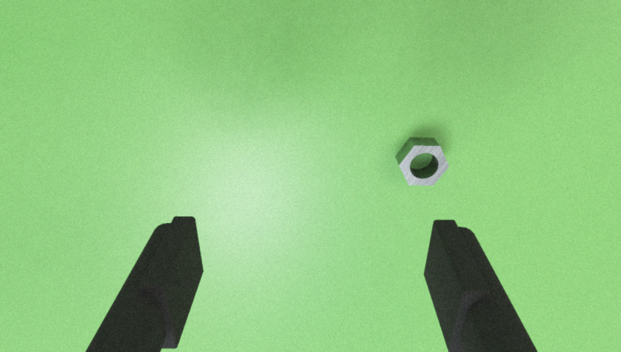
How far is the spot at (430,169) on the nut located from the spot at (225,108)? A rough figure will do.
4 inches
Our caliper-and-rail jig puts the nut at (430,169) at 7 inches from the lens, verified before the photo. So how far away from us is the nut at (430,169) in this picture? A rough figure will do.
7 inches
